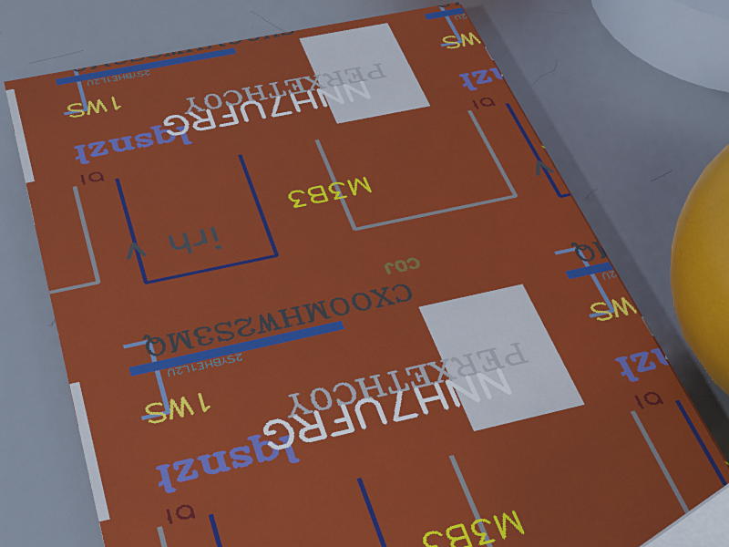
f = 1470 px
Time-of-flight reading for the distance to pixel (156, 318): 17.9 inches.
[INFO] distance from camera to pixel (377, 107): 20.7 inches.
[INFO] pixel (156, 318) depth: 17.9 inches.
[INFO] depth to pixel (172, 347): 17.6 inches.
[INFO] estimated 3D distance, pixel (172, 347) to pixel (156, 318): 0.5 inches.
